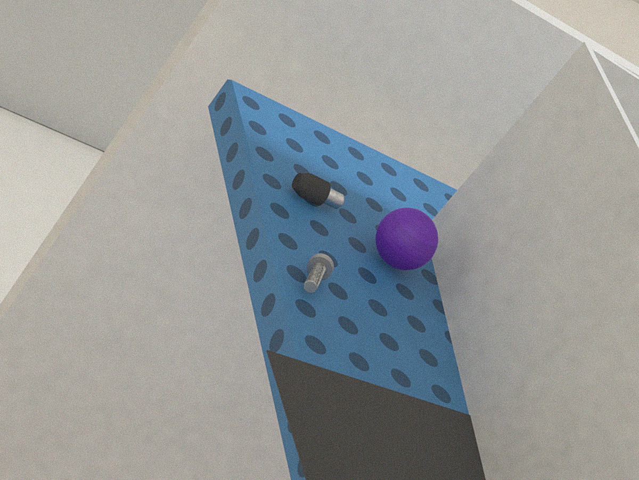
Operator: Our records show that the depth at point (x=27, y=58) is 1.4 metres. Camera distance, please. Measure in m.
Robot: 1.4 metres
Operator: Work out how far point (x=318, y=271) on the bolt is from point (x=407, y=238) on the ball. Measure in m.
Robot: About 0.062 metres
